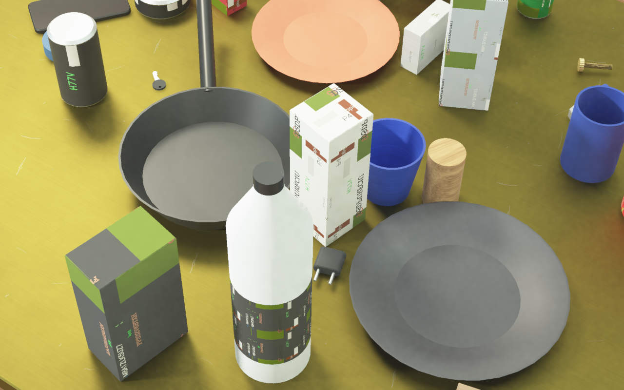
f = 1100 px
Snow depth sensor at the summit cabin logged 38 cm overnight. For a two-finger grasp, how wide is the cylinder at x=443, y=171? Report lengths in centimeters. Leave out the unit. 5
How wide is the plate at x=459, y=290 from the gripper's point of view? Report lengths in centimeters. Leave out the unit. 26
